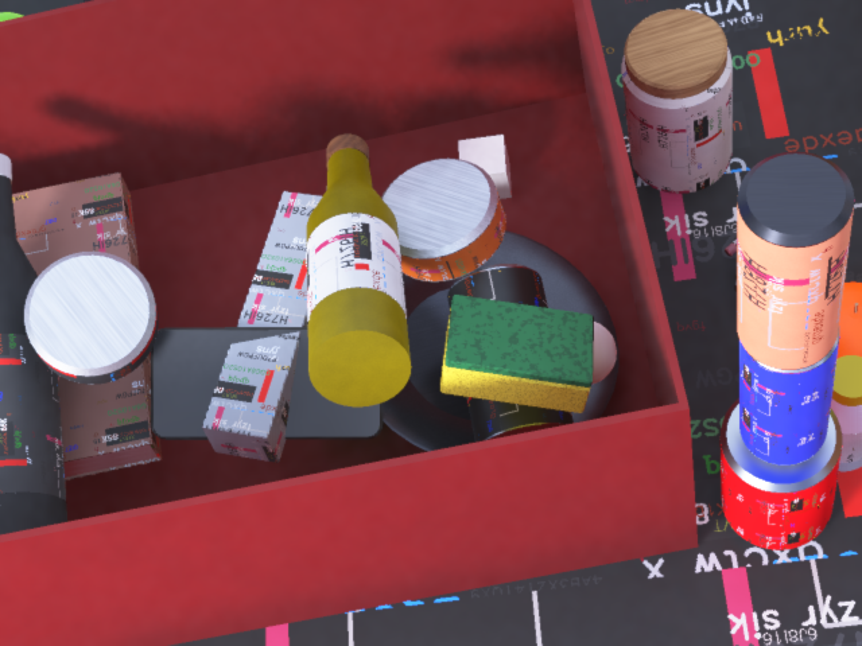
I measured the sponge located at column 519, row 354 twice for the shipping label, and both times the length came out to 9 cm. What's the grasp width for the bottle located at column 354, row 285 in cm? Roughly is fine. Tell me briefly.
6 cm
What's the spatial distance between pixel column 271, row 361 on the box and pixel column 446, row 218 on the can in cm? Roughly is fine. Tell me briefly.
15 cm
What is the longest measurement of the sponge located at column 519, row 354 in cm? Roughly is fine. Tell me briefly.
It's 9 cm long.
